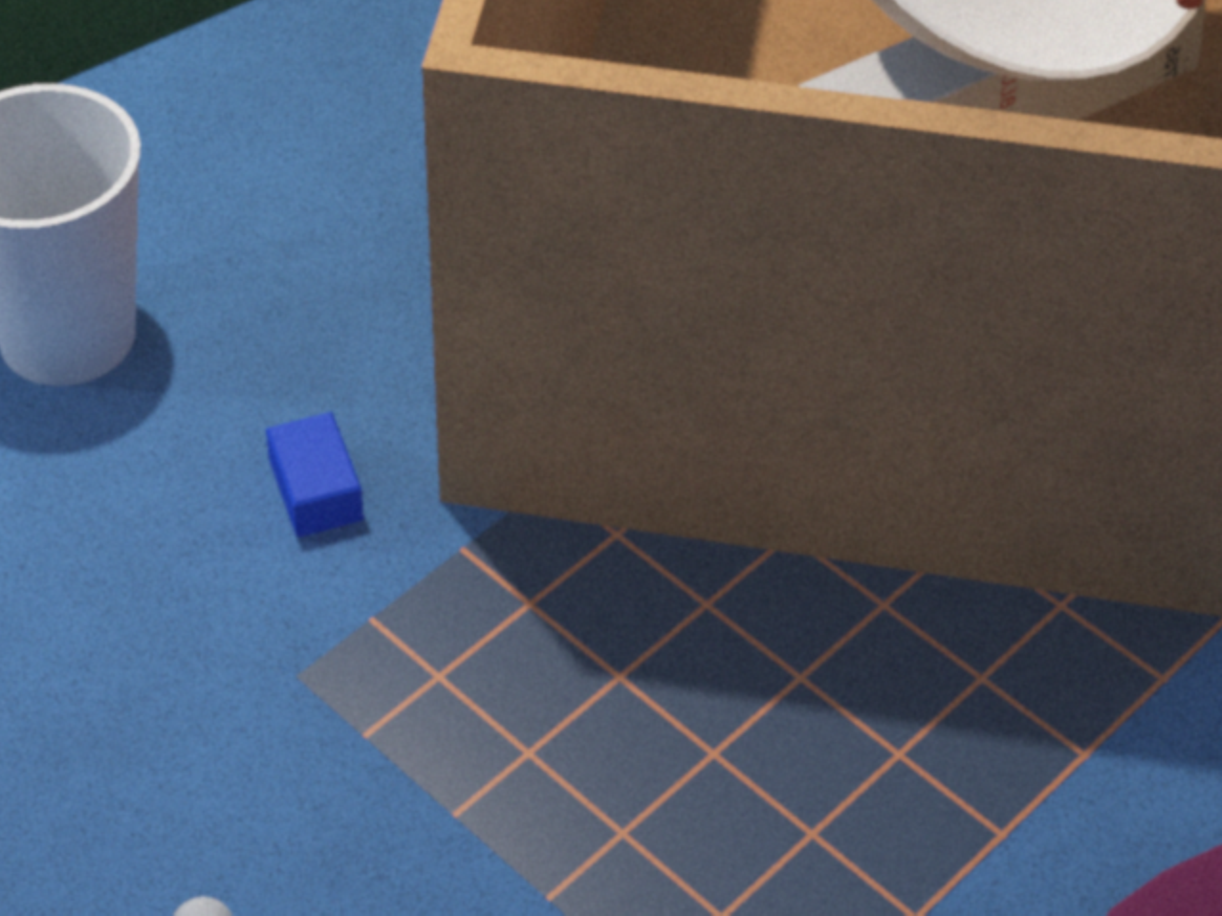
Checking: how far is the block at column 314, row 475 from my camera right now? ~41.7 inches
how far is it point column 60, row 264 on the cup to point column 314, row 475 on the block ~4.8 inches
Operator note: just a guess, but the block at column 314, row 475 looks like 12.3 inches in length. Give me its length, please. ~1.7 inches
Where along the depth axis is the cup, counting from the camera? ~41.8 inches
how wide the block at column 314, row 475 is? ~1.1 inches
